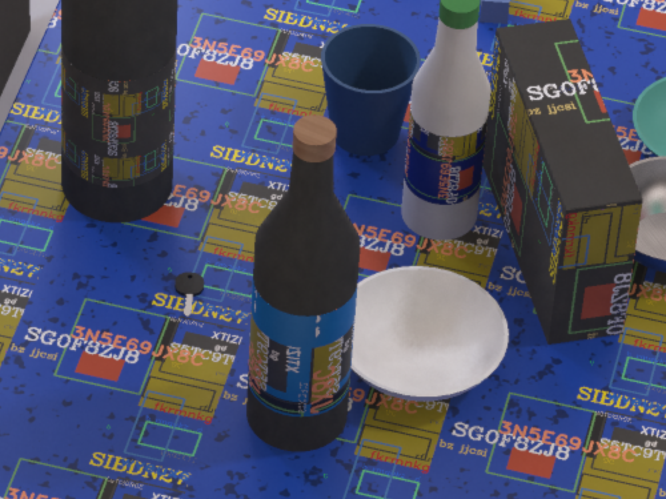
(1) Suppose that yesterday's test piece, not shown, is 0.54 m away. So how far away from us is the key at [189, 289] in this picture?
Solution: I'd say 3.02 m.
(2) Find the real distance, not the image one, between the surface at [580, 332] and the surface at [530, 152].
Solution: I get 0.14 m.
